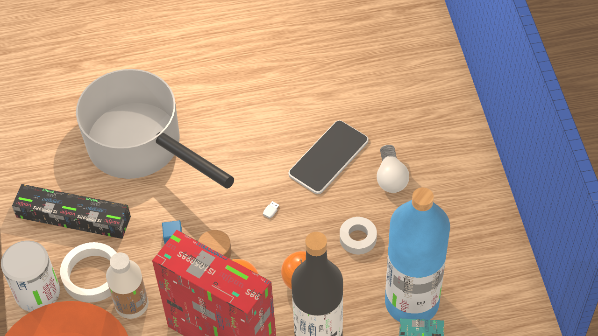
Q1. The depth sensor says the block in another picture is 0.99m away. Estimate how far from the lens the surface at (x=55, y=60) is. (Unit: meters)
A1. 2.34m

